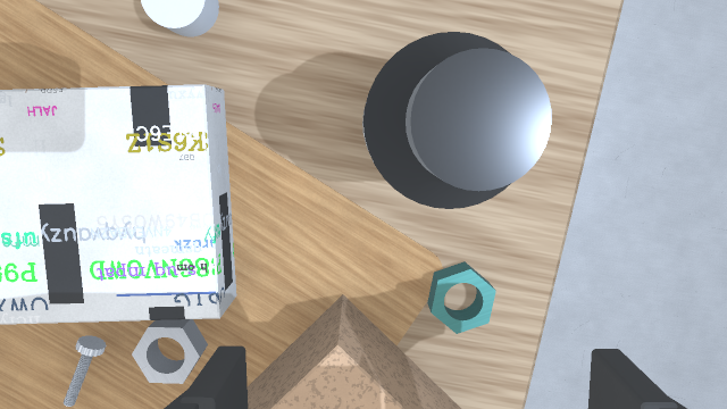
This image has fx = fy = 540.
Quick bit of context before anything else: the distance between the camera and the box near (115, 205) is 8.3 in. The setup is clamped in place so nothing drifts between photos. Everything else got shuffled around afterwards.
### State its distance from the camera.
8.3 in.

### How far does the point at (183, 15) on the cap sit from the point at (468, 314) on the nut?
6.8 in.

